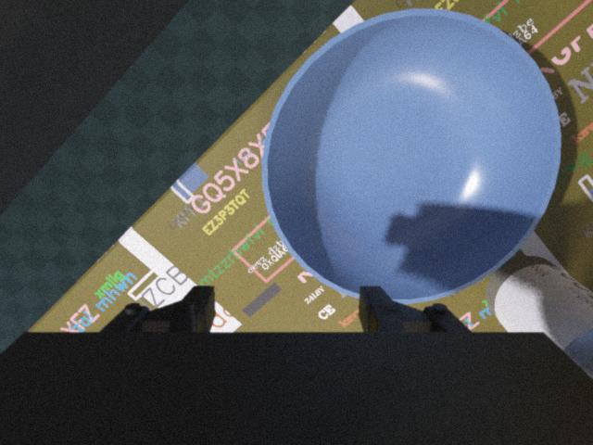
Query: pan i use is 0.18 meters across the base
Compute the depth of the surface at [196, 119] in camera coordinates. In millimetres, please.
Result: That's 1104 millimeters.
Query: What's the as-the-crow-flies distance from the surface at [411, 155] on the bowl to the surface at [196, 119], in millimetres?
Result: 923 millimeters
